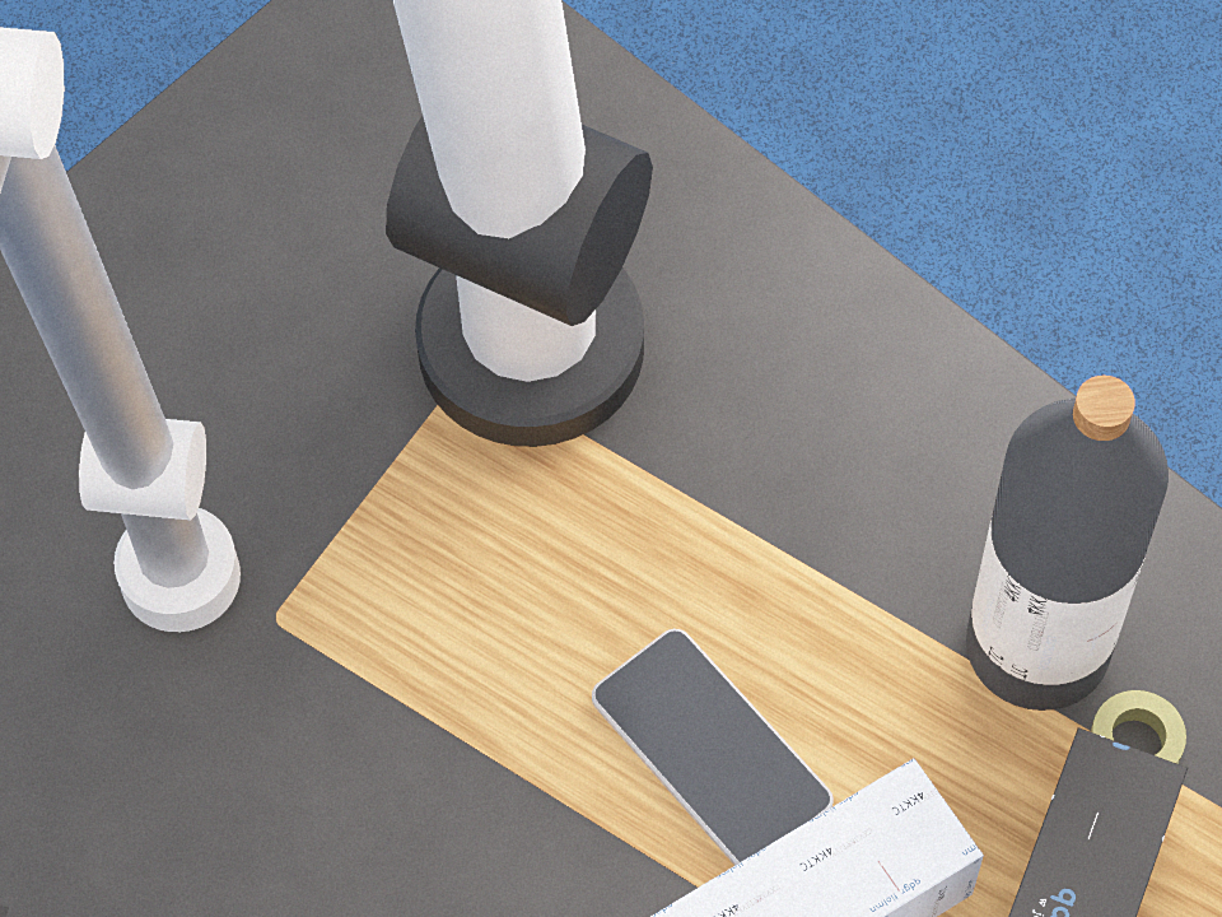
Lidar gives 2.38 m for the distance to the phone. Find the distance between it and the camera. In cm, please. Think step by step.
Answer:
Depth ≈ 238.0 cm (as stated)
There's nothing to calculate: the depth is 238.0 cm.
